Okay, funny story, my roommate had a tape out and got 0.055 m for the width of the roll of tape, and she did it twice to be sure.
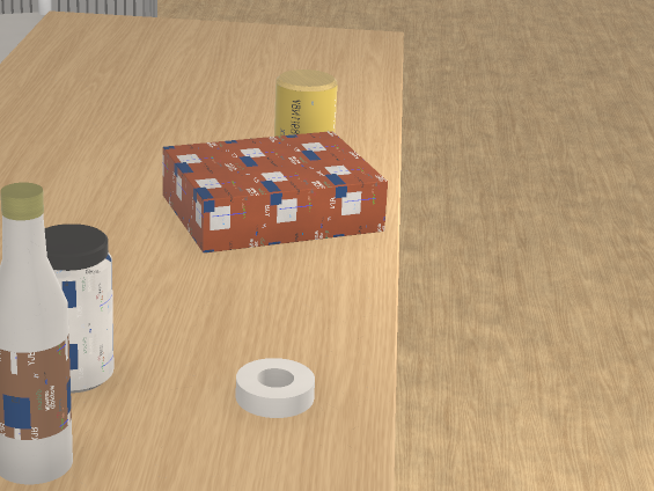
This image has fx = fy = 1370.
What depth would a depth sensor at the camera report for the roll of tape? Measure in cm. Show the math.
True span ≈ 5.5 cm, as given
Endpoints: (236, 387), (314, 387)
Span in pixels = 314 − 236 = 78 px
Depth = focal length × true span ÷ span in pixels = 1370 × 5.5 ÷ 78 = 96.6 cm
